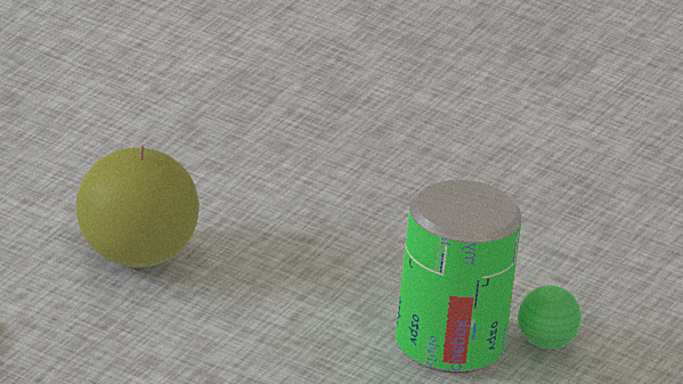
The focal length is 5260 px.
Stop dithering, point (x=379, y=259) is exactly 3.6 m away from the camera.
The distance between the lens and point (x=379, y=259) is 3.6 m.
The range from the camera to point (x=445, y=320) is 3.46 m.
